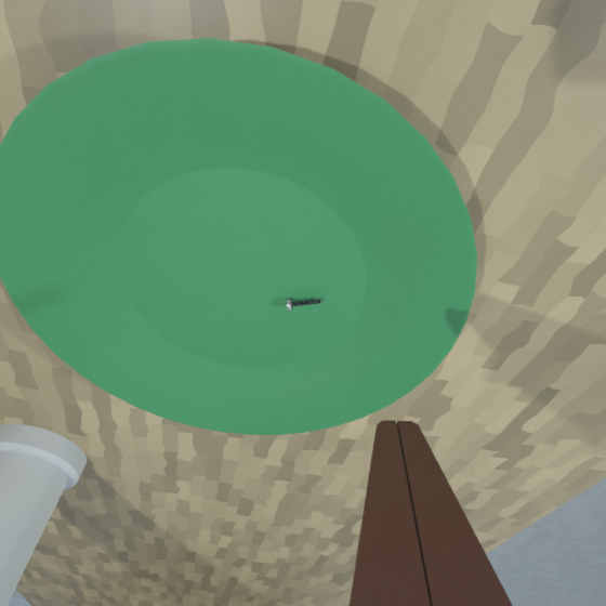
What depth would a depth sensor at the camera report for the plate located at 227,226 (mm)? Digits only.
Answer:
201
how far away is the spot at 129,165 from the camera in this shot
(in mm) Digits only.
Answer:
177
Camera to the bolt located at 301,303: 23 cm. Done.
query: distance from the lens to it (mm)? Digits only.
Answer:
230
